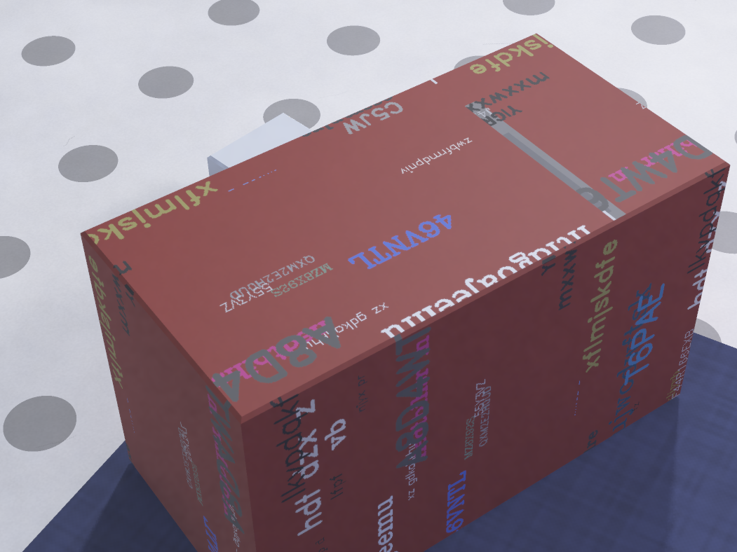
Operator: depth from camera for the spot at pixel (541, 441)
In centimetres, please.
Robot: 31.9
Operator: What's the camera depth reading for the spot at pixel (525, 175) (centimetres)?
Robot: 29.4
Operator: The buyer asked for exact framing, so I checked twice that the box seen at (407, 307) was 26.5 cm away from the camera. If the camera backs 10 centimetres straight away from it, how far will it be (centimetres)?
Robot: 36.5
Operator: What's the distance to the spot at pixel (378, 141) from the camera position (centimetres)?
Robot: 30.4
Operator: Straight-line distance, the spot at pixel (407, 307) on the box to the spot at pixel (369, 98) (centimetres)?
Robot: 19.8
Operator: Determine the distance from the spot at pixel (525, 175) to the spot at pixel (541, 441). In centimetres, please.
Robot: 6.7
